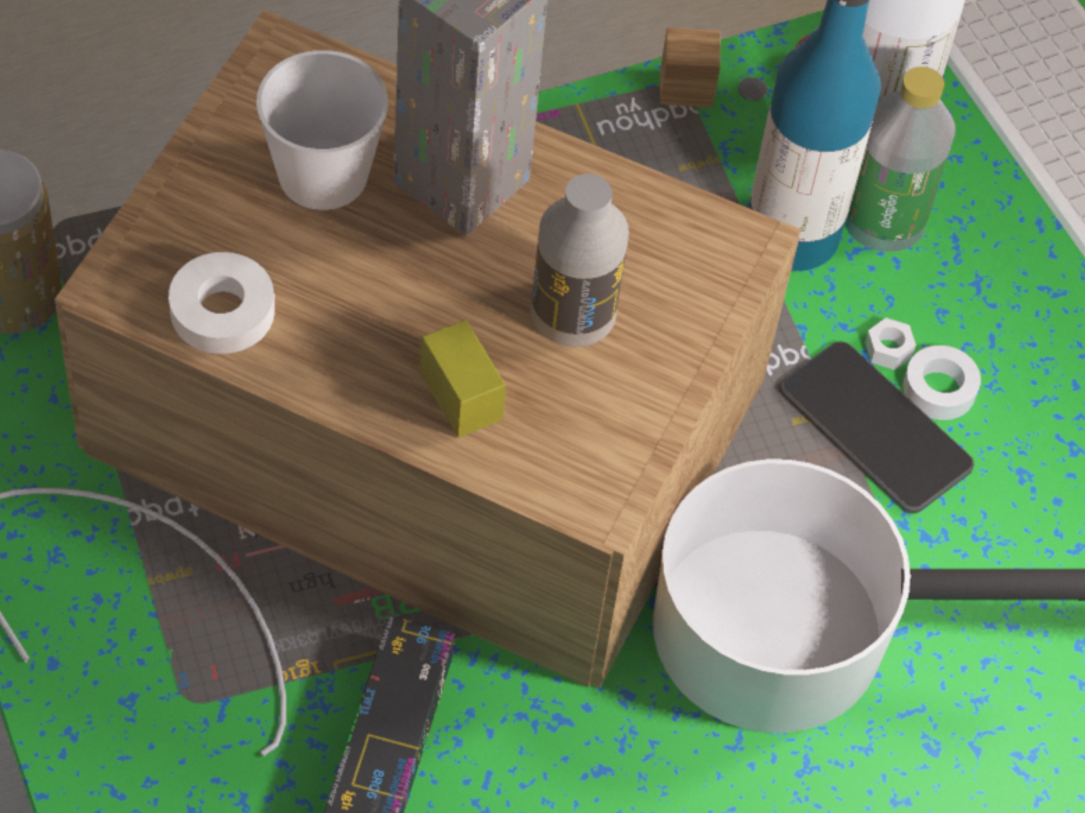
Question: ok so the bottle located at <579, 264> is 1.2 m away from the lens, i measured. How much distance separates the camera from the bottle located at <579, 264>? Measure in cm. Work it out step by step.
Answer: Distance from the camera ≈ 120.0 cm (as stated)
No estimate is needed, so the answer is 120.0 cm.
